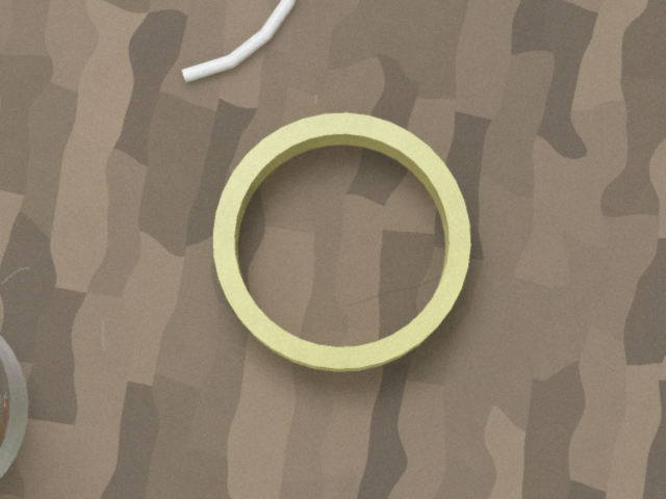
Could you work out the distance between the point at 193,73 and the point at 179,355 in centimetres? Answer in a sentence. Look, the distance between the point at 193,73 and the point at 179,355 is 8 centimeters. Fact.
The stated value is 8 centimeters.
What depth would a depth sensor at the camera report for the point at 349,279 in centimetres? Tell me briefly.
54.7 centimeters.
